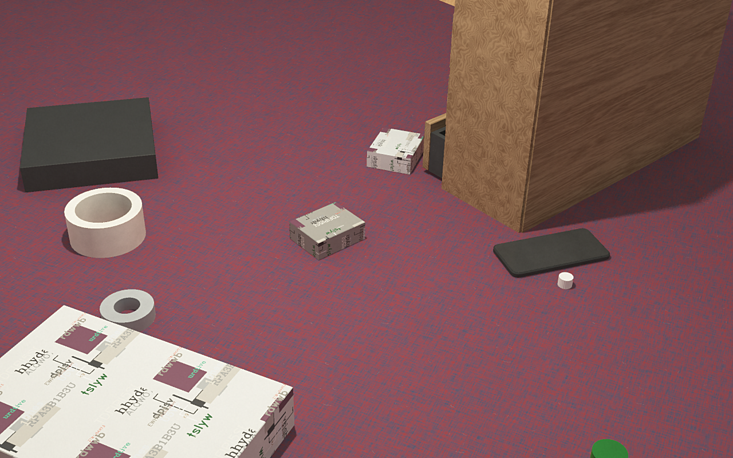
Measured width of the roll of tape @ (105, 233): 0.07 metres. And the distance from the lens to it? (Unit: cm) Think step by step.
True size: about 7.0 cm, as given
Edges: (67, 228), (143, 217)
Size in the image = sqrt((143 - 67)^2 + (228 - 217)^2) = 77 px
Focal length: about 940 px
Distance from the camera = focal length * true size / size in the image = 940 * 7.0 / 77 = 85.5 cm
